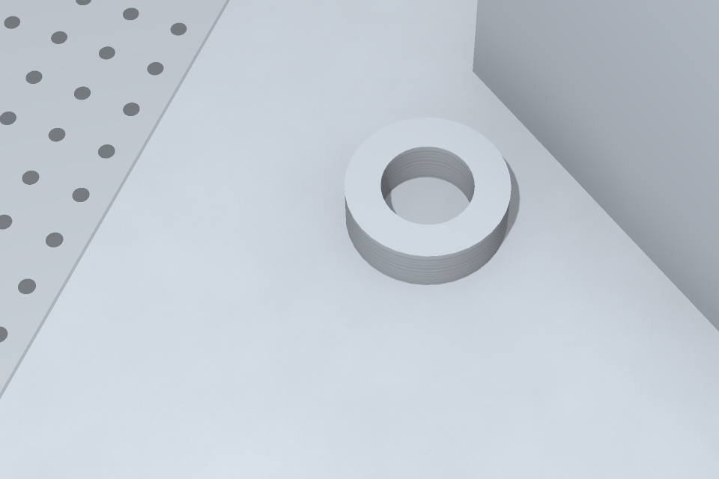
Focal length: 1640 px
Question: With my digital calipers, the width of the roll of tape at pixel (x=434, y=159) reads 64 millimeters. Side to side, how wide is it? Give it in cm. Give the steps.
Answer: True size = 6.4 cm, as given
So the width is 6.4 cm.
